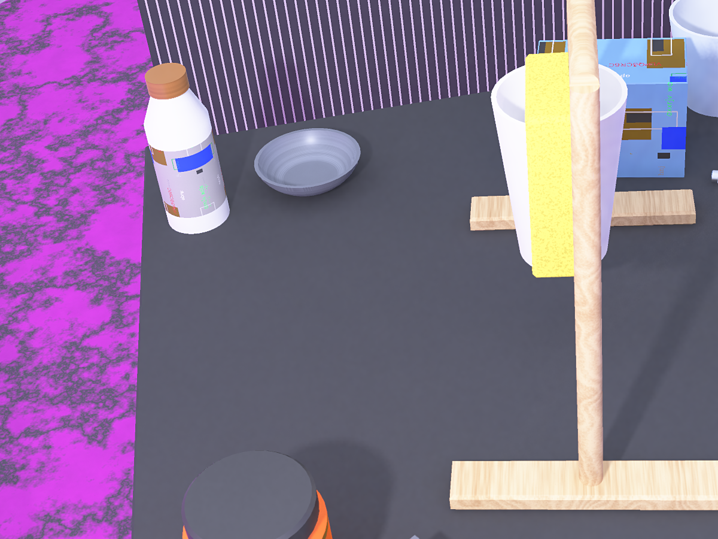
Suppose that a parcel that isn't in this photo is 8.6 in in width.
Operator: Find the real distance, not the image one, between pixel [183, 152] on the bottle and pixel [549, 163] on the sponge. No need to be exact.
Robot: roughly 15 in
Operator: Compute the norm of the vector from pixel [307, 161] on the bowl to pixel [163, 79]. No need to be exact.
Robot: roughly 6 in
